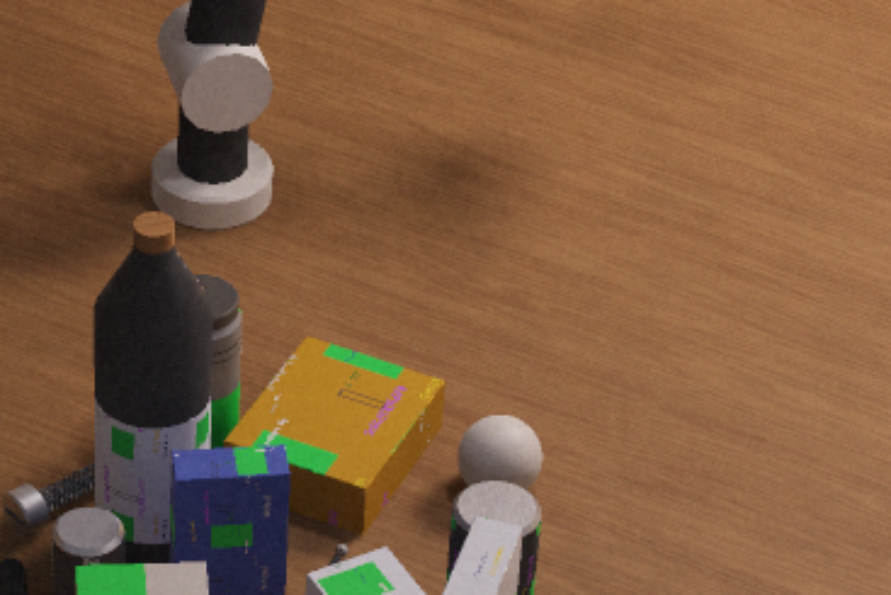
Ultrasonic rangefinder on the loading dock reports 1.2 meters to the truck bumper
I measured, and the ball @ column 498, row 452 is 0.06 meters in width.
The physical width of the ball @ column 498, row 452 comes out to 0.06 meters.
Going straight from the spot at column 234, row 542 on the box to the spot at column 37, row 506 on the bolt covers 0.21 meters.
